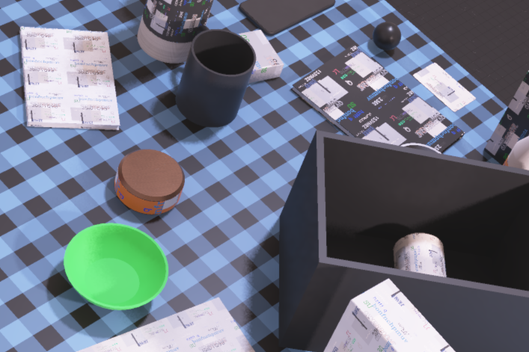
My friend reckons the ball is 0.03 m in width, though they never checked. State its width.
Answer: Probably around 0.04 m.
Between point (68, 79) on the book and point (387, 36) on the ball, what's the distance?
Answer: Roughly 0.49 m in a straight line.
